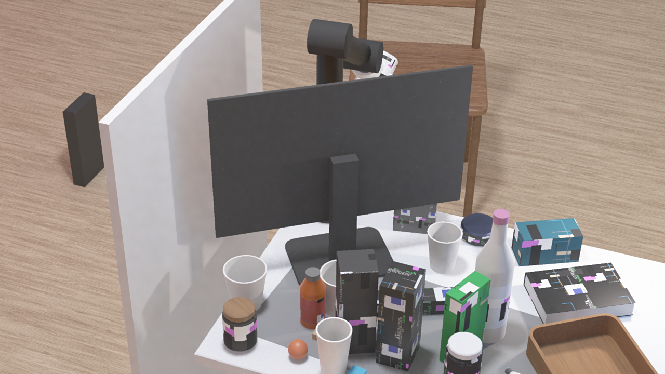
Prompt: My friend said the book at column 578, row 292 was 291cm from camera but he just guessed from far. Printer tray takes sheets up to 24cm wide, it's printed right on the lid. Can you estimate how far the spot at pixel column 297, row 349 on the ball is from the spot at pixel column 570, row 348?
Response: 55cm

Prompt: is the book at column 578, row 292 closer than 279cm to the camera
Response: yes

